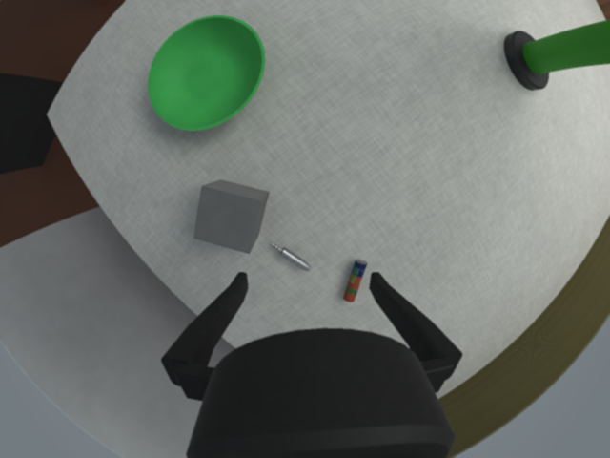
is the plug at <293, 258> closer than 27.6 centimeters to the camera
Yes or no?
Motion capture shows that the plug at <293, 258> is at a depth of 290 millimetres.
No.
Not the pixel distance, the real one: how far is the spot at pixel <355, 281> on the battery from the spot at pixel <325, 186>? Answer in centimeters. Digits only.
12
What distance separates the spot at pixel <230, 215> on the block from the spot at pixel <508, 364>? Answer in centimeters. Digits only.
60.5
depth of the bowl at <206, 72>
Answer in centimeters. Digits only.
23
